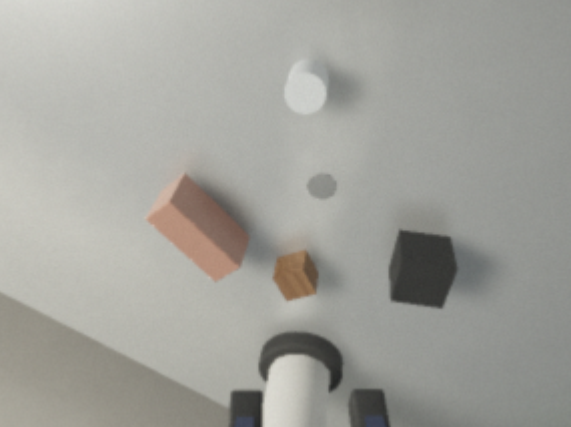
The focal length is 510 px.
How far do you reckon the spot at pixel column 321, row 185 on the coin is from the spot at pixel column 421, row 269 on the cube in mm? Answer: 103 mm
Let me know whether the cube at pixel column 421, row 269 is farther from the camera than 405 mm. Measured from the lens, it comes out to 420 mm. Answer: yes
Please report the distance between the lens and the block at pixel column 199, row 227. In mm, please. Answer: 424 mm
